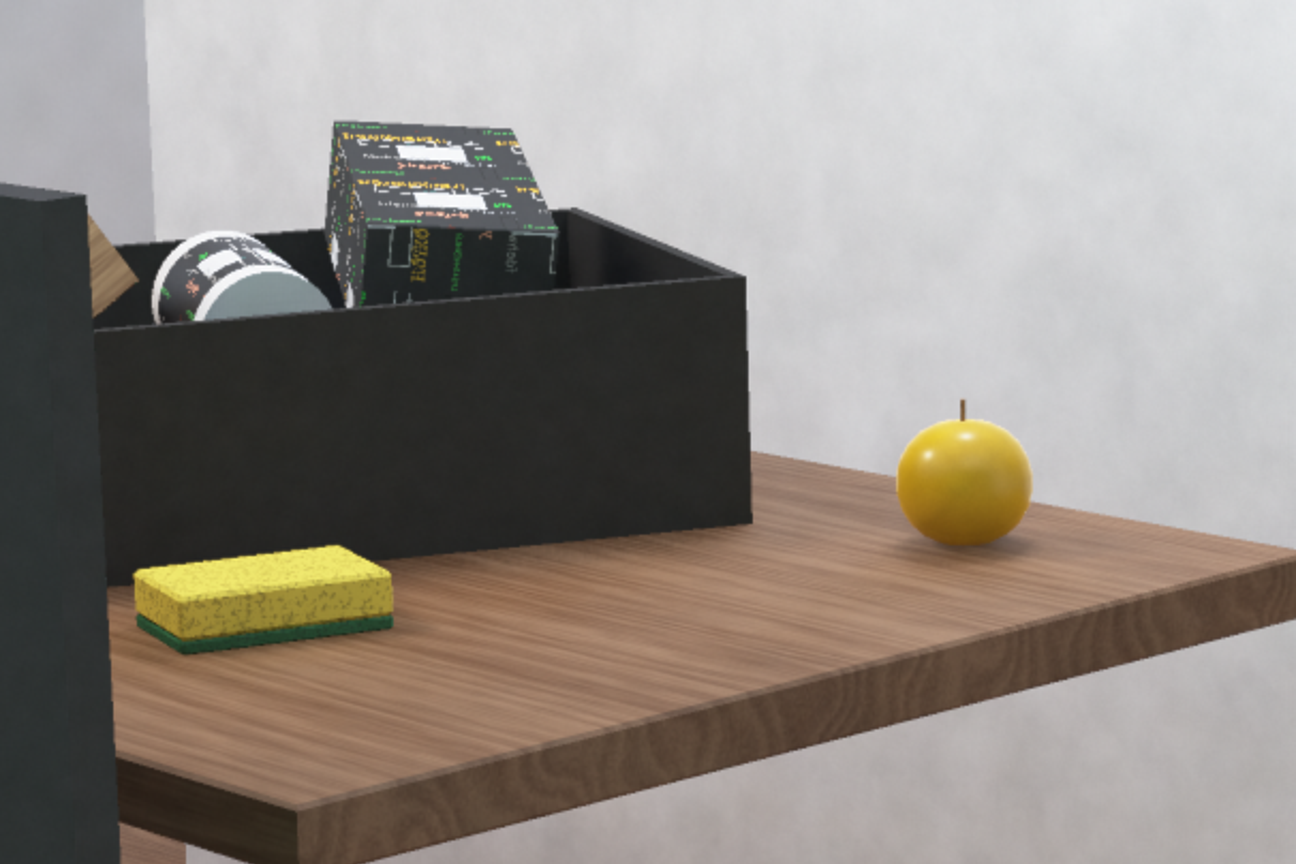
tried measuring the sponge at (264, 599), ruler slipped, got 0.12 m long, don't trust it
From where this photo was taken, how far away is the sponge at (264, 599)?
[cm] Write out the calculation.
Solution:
Physical size ≈ 11.1 cm
Edges: (138, 615), (389, 584)
Size in pixels = √((389 − 138)² + (615 − 584)²) = 253 px
Focal length ≈ 4670 px
Depth = focal length × physical size ÷ size in pixels = 4670 × 11.1 ÷ 253 = 204.9 cm
